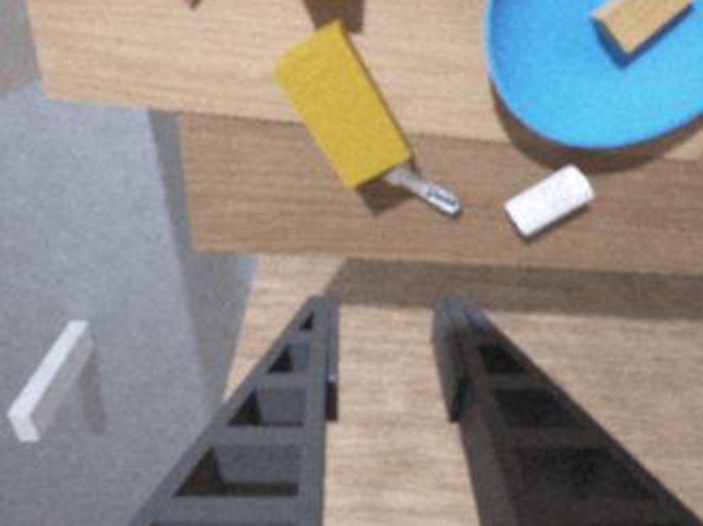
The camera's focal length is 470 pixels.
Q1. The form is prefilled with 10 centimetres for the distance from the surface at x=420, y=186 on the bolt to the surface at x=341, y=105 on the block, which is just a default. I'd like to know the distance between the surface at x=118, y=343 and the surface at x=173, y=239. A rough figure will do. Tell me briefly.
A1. 50 centimetres or so.

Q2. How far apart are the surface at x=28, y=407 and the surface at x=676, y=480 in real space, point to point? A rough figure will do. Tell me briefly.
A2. Approximately 144 centimetres.

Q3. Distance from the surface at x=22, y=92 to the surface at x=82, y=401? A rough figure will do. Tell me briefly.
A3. 118 centimetres or so.

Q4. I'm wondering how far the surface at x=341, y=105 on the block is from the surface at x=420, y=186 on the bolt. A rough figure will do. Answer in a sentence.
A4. They're about 9 centimetres apart.

